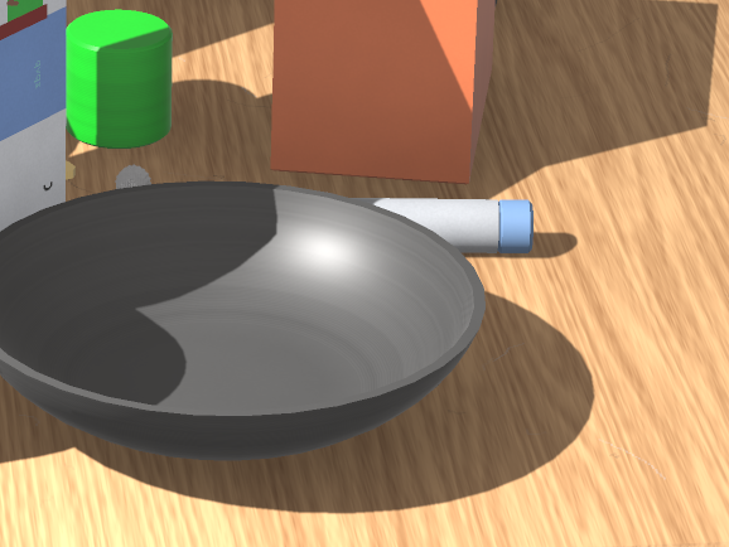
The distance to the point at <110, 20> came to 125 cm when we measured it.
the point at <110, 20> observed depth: 125 cm
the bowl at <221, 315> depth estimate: 115 cm
